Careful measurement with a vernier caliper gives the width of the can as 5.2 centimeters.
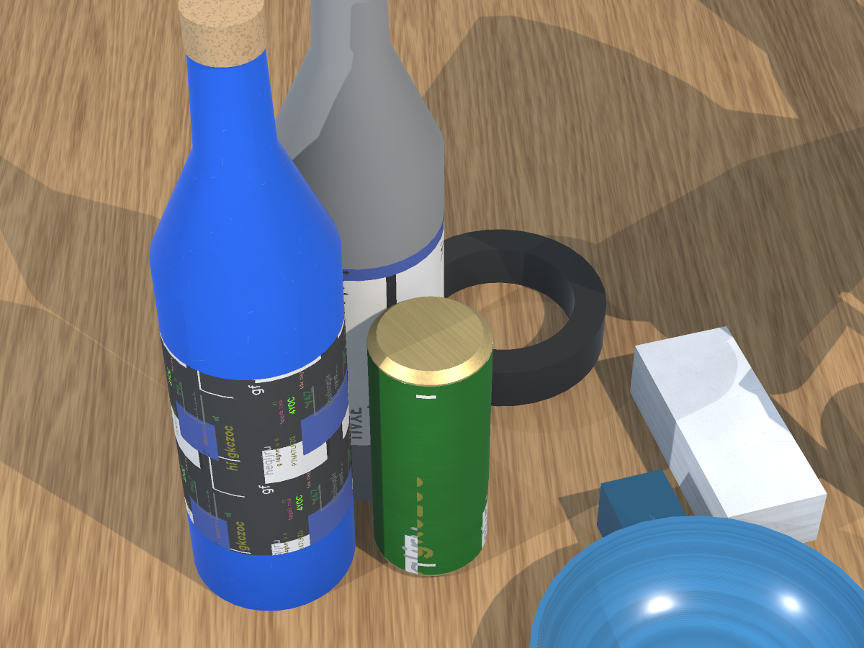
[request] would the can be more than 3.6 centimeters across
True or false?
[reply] True
